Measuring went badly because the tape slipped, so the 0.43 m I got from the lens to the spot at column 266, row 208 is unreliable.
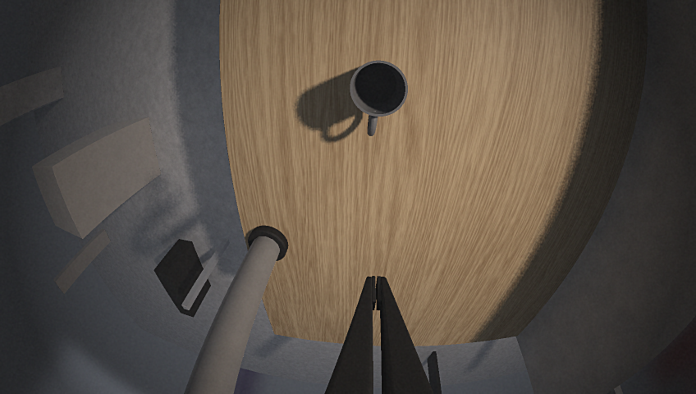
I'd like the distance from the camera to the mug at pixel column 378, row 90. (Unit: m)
Roughly 0.36 m.
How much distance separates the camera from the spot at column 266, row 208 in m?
That's 0.49 m.
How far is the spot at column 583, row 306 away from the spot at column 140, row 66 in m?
Close to 2.56 m.
